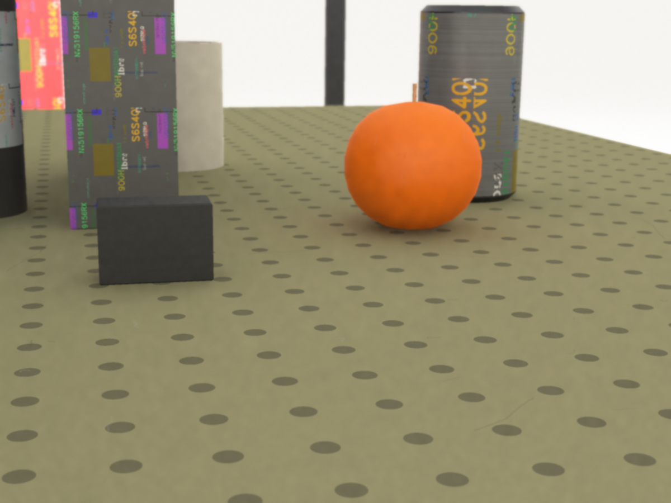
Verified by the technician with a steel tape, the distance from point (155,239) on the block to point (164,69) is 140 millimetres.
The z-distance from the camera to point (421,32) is 654 millimetres.
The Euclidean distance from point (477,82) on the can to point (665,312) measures 255 millimetres.
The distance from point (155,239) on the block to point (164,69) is 140 millimetres.
